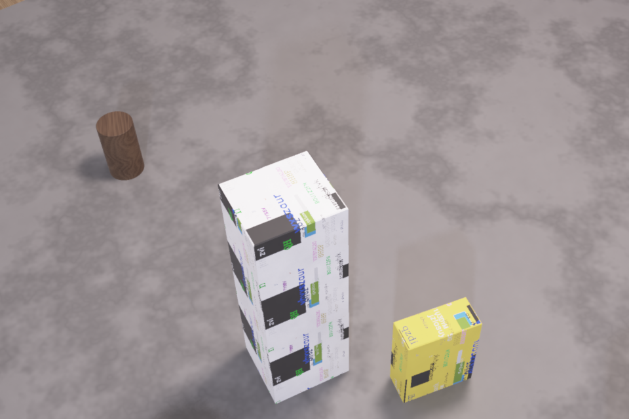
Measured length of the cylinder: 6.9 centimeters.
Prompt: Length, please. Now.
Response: 6.9 centimeters

